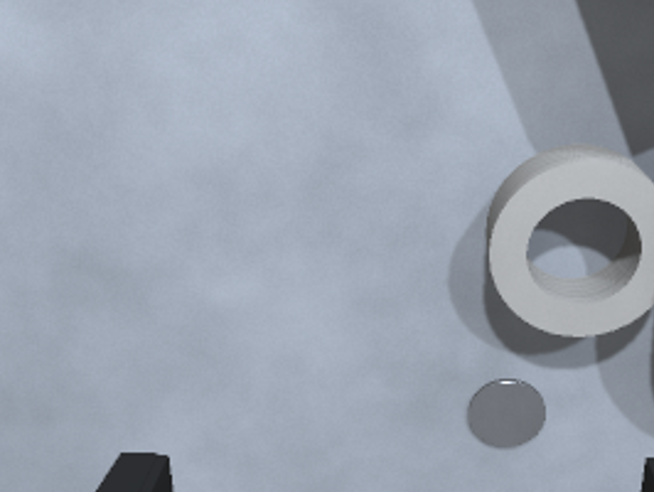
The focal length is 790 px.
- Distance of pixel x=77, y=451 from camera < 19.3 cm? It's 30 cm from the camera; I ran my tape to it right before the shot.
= no
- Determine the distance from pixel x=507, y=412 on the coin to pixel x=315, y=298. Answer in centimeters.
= 7.7
